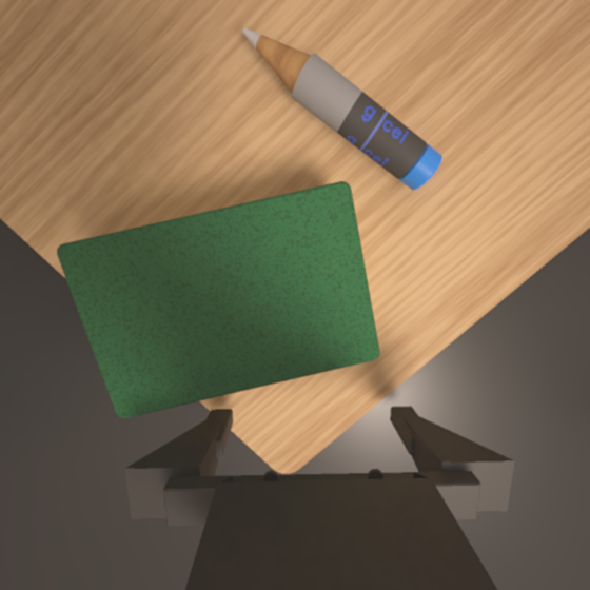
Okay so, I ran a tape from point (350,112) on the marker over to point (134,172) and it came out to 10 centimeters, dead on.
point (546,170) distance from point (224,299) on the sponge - 17 centimeters.
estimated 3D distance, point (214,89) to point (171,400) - 14 centimeters.
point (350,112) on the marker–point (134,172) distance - 10 centimeters.
